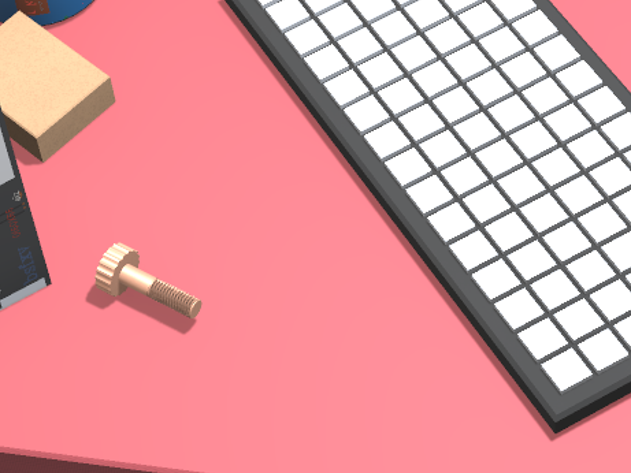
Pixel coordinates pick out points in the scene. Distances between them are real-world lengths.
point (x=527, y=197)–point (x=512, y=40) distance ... 94 millimeters
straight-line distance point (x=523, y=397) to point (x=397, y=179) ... 124 millimeters
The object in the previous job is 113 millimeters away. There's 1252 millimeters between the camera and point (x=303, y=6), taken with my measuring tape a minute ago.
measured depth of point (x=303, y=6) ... 1252 millimeters
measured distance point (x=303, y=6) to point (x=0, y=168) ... 217 millimeters
